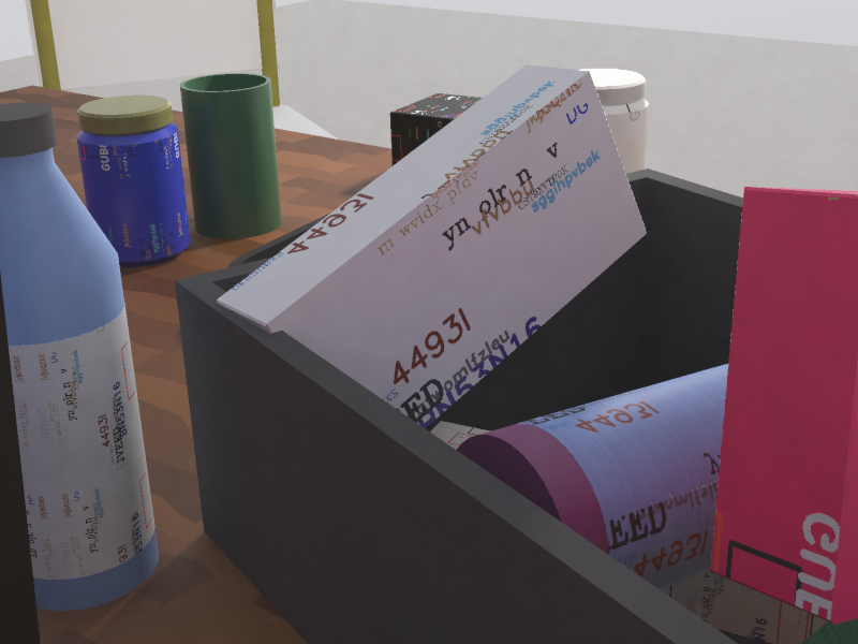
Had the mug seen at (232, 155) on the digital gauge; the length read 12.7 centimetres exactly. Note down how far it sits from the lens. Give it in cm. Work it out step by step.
True size: about 12.7 cm (given)
Opposite edges: (224, 74), (237, 237)
Apparent size = sqrt((237 - 224)^2 + (237 - 74)^2) = 164 px
Focal length: about 1210 px
Depth = focal length * true size / apparent size = 1210 * 12.7 / 164 = 93.7 cm
